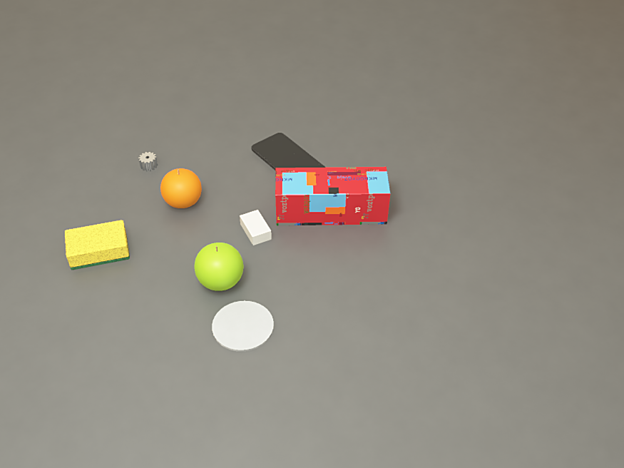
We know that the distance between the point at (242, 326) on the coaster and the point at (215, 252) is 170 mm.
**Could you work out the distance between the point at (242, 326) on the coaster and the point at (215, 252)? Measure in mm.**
170

